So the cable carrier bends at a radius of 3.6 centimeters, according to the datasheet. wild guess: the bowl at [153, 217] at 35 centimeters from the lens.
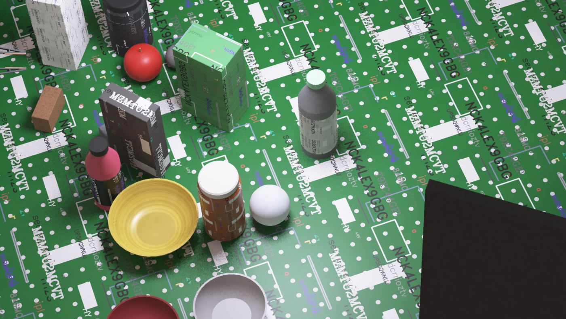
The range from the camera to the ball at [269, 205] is 265 centimeters.
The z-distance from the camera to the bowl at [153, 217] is 271 centimeters.
